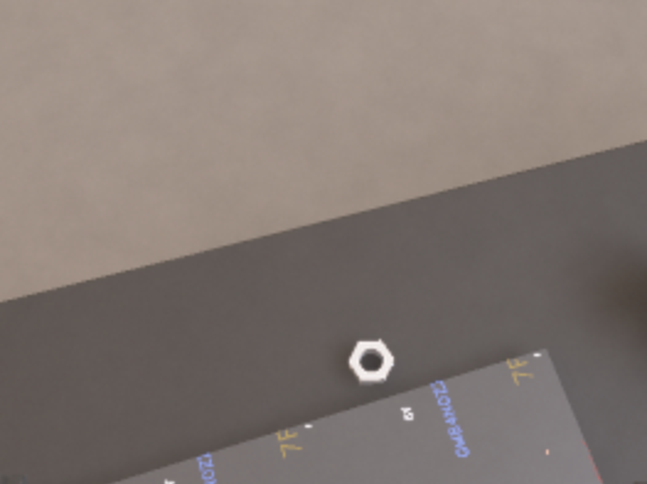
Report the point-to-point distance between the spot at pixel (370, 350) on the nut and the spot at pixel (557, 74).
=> ~985 mm
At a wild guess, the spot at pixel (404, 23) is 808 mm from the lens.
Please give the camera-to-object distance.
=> Roughly 1294 mm.
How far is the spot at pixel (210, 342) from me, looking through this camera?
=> I'd say 374 mm.
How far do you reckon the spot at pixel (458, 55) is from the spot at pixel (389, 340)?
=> About 966 mm apart.
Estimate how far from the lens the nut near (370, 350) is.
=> It's about 366 mm away.
